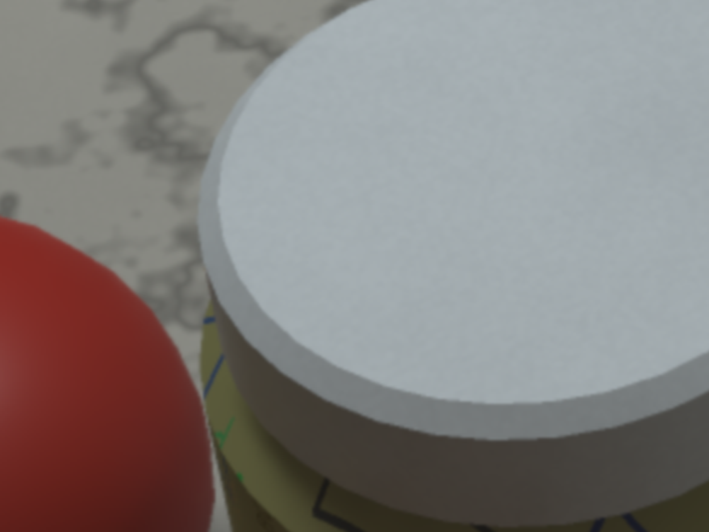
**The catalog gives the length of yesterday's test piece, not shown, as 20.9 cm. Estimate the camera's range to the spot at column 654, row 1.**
29.6 cm.

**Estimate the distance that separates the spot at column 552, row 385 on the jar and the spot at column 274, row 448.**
3.1 cm.

